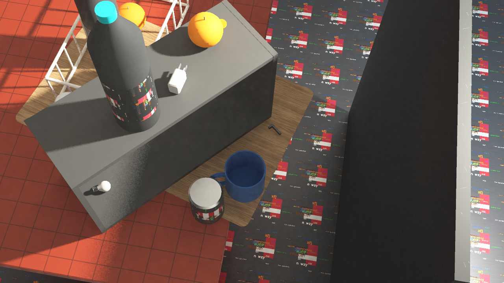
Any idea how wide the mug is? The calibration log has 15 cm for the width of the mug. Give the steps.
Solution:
Physical span ≈ 15.0 cm (your figure)
So the width is 15.0 cm.
